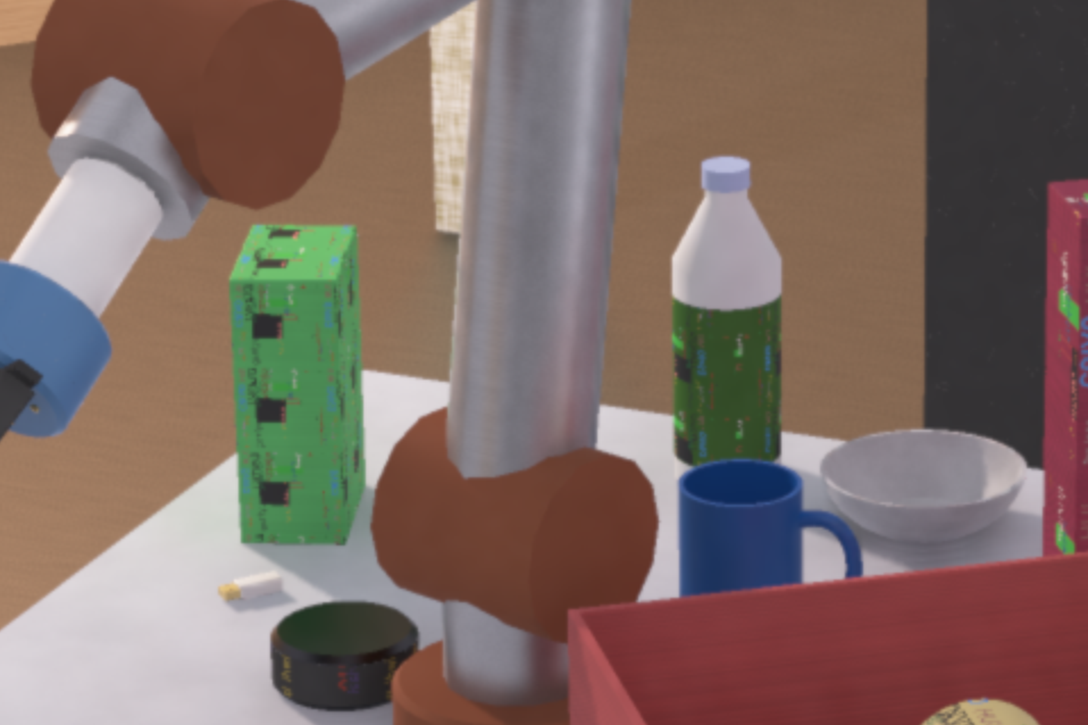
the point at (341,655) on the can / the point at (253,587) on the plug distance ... 0.17 metres
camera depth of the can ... 2.94 metres
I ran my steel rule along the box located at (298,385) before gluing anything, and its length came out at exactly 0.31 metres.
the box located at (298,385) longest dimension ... 0.31 metres
